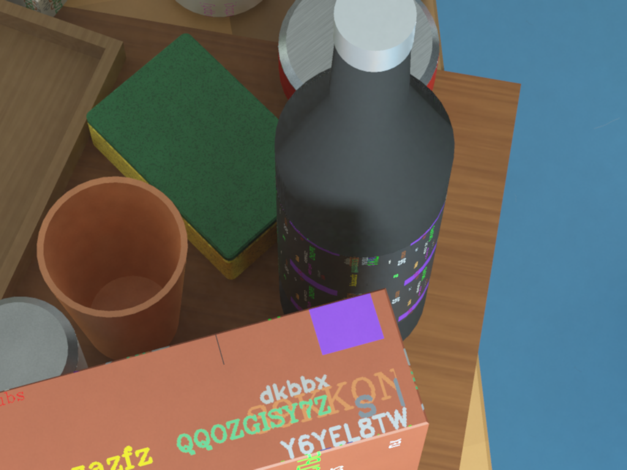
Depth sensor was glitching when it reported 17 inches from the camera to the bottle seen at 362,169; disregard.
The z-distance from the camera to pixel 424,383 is 36 inches.
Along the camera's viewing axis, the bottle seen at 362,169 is 28.4 inches out.
